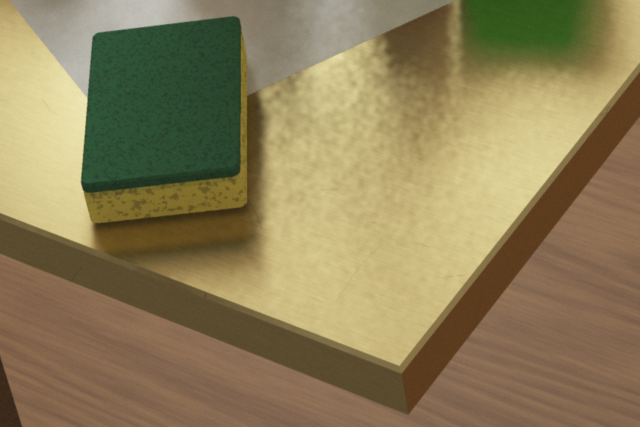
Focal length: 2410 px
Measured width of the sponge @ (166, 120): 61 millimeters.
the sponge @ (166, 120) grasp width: 61 millimeters
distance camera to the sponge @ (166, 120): 908 millimeters
